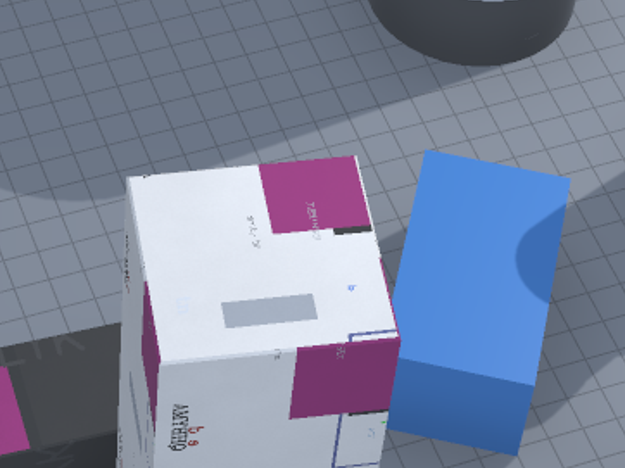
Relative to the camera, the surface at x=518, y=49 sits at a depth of 108cm.
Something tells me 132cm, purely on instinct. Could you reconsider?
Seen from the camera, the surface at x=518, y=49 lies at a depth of 108cm.
